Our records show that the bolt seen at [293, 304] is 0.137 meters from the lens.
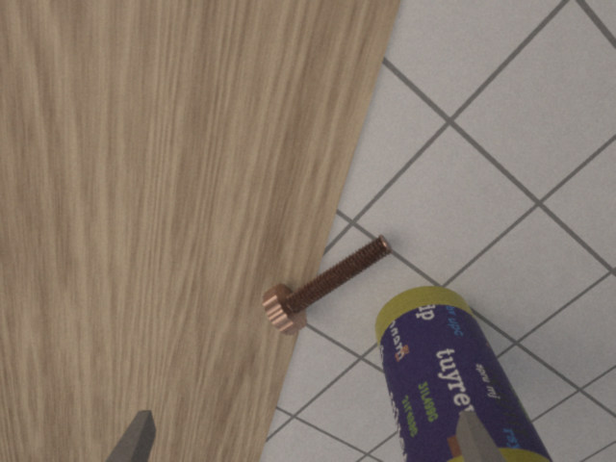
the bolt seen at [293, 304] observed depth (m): 0.137
